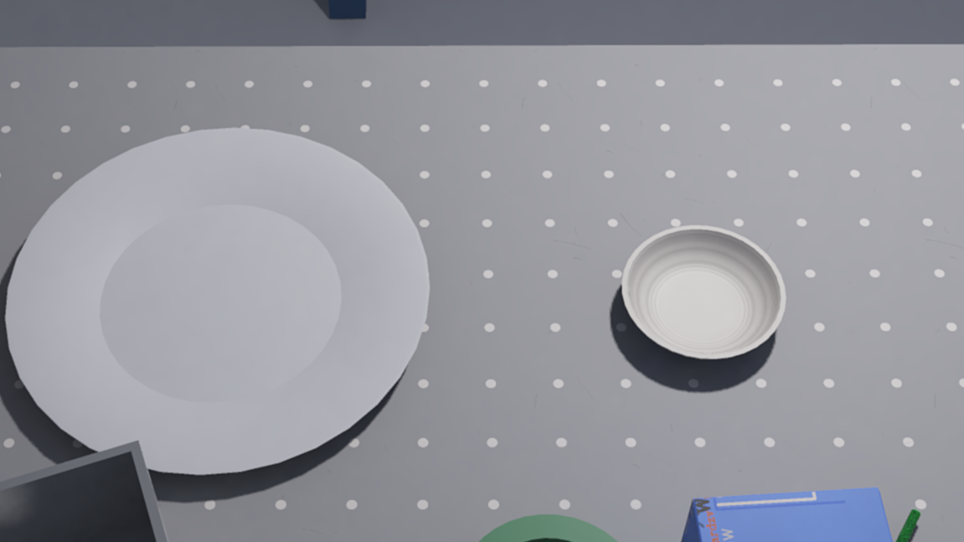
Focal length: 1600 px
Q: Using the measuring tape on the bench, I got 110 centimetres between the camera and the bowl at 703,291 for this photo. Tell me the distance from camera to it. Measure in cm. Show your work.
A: Distance ≈ 110.0 cm (your figure)
So the depth is 110.0 cm.
